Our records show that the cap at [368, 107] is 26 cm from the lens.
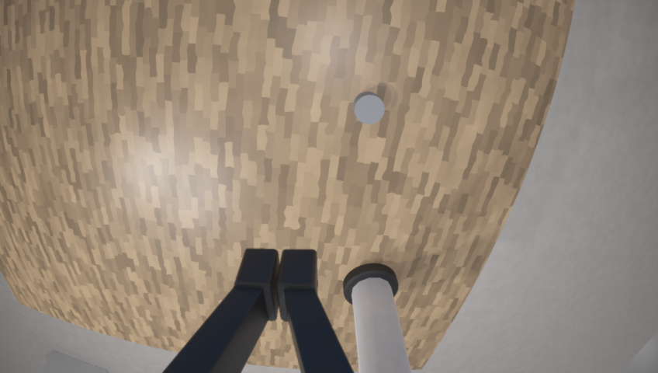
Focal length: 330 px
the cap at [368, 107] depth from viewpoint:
26 cm
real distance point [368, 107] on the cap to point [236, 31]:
13 cm
